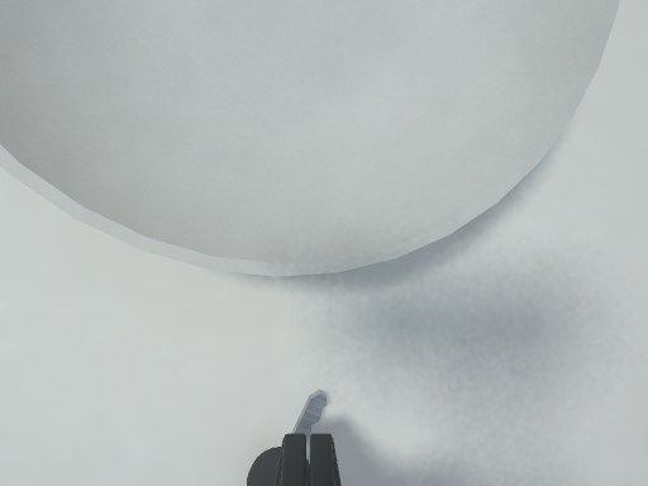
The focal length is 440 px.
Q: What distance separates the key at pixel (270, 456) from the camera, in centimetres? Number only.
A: 13.9
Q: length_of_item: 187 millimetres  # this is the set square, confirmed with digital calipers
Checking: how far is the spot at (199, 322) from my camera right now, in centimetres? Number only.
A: 13.5
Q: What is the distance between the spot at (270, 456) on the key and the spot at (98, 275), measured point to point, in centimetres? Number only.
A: 7.7
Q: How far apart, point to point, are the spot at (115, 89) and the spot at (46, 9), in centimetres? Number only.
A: 2.3
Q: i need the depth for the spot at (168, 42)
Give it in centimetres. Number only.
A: 12.1
